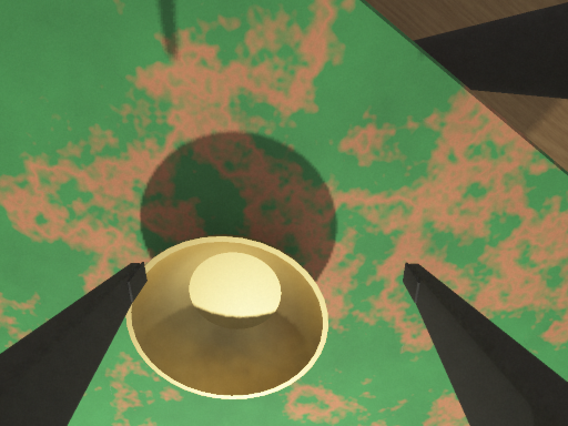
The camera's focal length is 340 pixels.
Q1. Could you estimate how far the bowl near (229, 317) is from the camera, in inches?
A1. 9.1 inches

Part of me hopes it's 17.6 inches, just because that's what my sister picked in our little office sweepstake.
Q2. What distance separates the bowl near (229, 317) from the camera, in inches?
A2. 9.1 inches

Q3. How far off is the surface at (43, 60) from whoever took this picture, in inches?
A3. 6.9 inches

